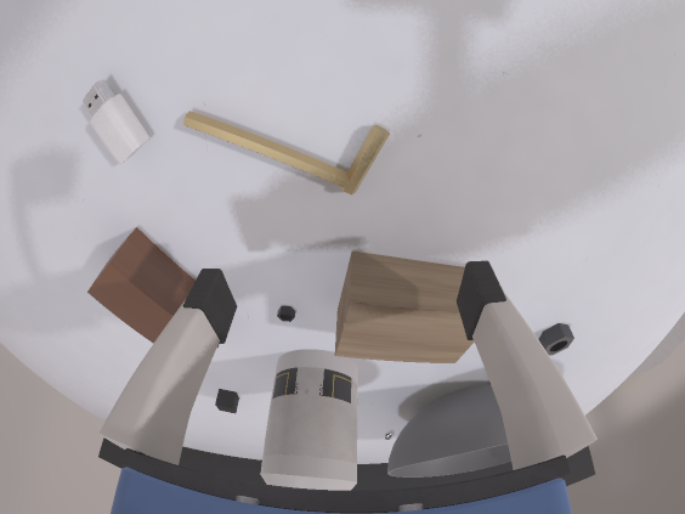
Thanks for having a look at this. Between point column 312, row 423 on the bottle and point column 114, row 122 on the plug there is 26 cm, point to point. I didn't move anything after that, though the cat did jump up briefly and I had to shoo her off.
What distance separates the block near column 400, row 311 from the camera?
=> around 17.1 cm
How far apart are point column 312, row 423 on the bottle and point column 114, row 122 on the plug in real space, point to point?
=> 26 cm
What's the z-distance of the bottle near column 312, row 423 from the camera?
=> around 23.2 cm
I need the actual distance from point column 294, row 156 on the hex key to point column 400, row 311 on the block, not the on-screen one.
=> around 10.4 cm
